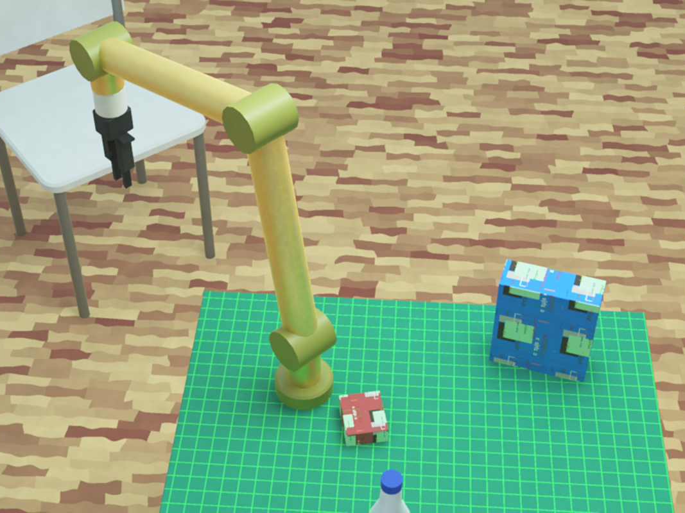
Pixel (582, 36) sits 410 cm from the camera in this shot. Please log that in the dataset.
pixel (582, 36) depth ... 410 cm.
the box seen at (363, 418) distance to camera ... 201 cm.
